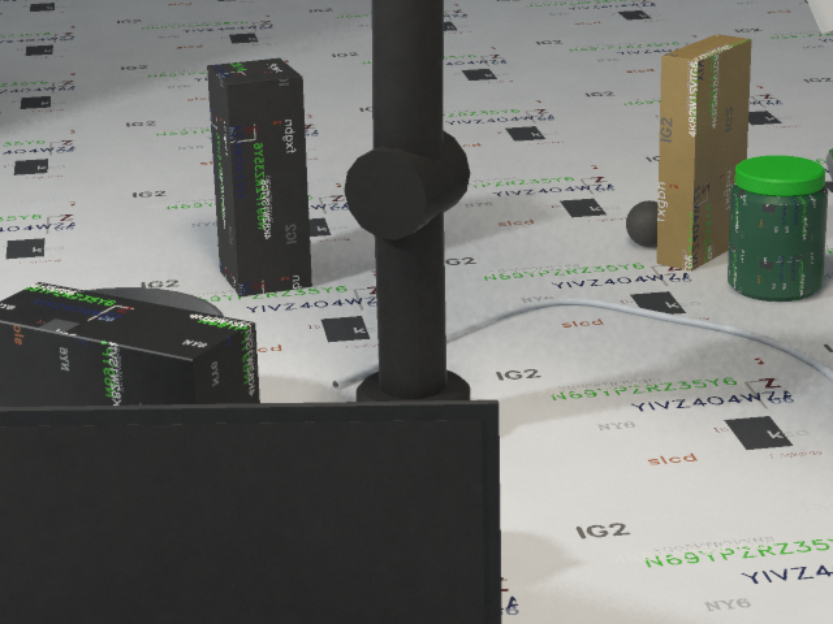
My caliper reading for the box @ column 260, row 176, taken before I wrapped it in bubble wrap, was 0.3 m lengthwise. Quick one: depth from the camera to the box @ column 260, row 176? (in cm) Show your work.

True span = 30.0 cm (your figure)
Opposite edges: (254, 61), (268, 292)
Apparent span = √((268 - 254)² + (292 - 61)²) = 231 px
Focal length ≈ 1980 px
Distance = focal length × true span / apparent span = 1980 × 30.0 / 231 = 257.1 cm
